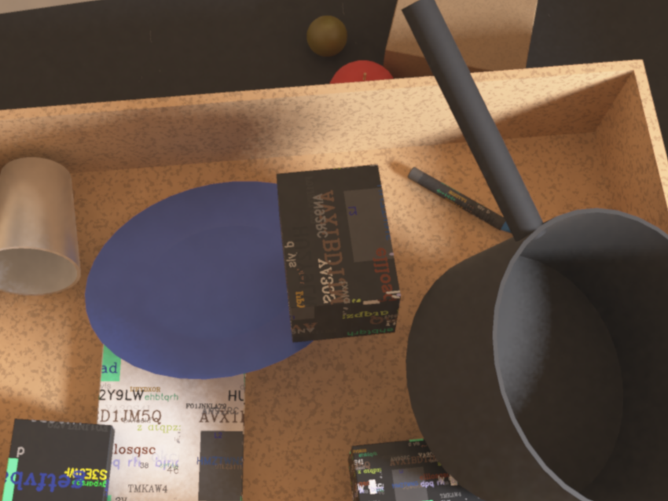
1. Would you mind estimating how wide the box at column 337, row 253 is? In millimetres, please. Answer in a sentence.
The width across the box at column 337, row 253 works out to 80mm.
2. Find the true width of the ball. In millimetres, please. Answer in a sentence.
Edge to edge, the ball spans 39mm.
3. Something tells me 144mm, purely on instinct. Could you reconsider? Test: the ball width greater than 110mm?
No.
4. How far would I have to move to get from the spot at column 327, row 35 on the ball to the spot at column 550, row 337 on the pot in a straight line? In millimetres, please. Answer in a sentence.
Between the spot at column 327, row 35 on the ball and the spot at column 550, row 337 on the pot, the distance is 362mm.
